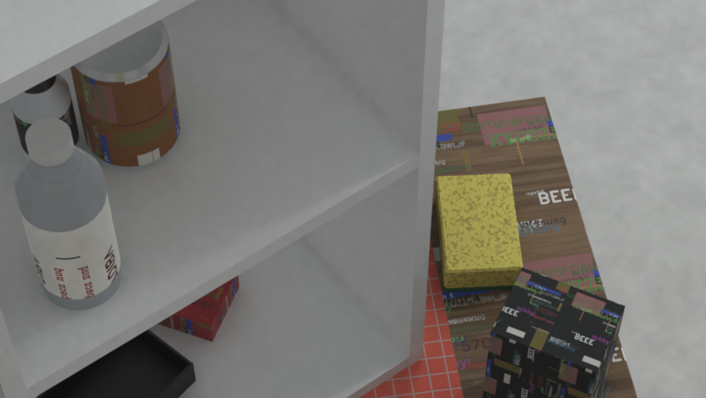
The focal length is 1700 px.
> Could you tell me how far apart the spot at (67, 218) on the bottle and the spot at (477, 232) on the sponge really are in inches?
22.4 inches
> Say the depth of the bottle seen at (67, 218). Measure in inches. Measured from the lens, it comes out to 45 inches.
45 inches
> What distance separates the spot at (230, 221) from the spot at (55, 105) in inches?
6.1 inches
